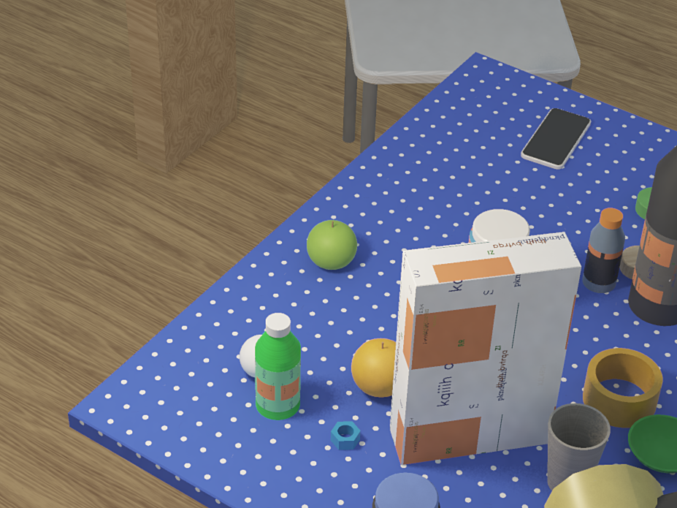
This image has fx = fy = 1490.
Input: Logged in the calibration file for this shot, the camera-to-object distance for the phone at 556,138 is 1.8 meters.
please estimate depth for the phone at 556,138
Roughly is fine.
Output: 1.8 meters
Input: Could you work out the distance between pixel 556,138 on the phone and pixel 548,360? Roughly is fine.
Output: approx. 0.5 meters
